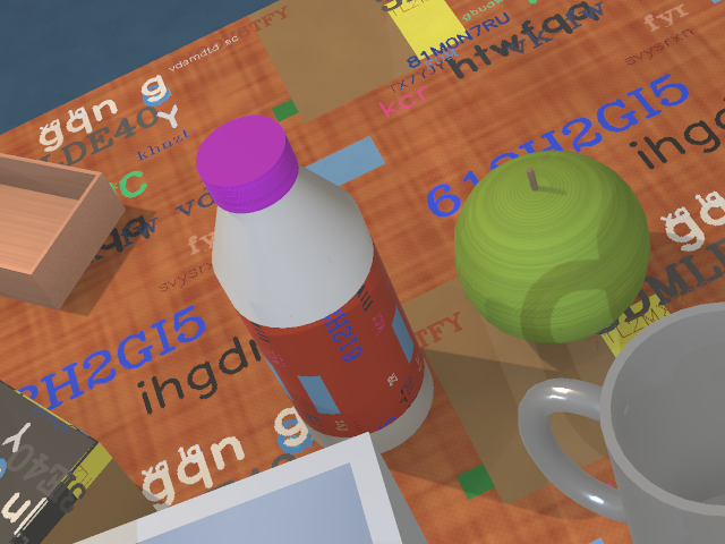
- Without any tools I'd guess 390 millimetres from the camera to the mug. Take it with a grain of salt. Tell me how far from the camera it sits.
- Around 400 millimetres.
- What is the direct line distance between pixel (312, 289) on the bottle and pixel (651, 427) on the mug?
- Around 116 millimetres.
